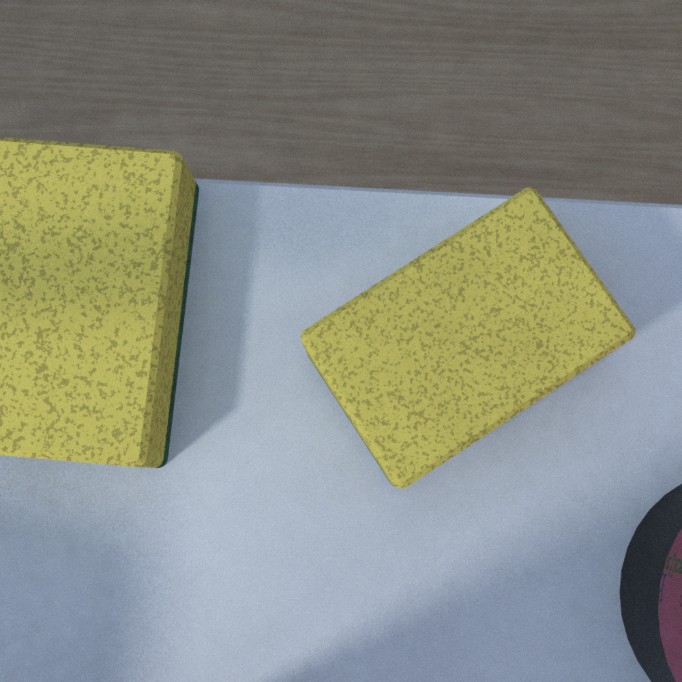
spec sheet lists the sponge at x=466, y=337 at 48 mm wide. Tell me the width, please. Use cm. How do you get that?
True size = 4.8 cm (given)
So the width is 4.8 cm.
